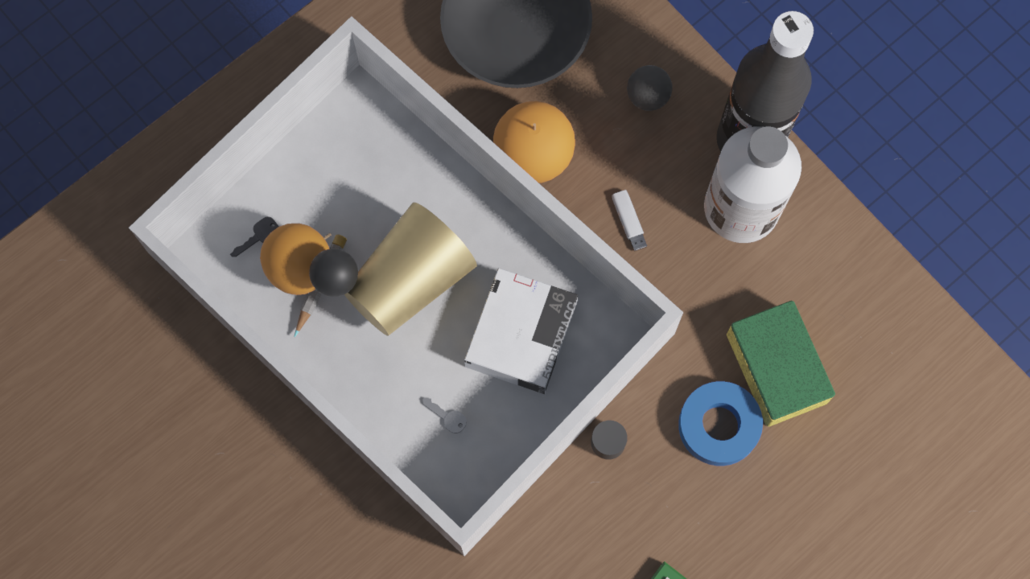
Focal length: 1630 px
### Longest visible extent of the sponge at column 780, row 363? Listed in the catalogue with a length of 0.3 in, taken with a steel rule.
It looks closer to 0.3 feet, so I'd double-check that 0.3 in.

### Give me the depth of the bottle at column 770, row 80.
Around 4.2 feet.

